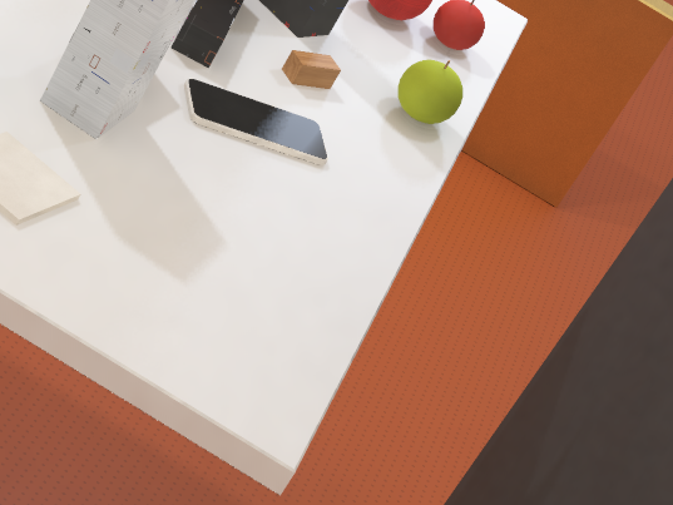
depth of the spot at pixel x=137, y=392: 1.81 m
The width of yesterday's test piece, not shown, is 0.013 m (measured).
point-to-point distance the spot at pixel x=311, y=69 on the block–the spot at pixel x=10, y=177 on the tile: 0.5 m
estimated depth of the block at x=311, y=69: 2.34 m
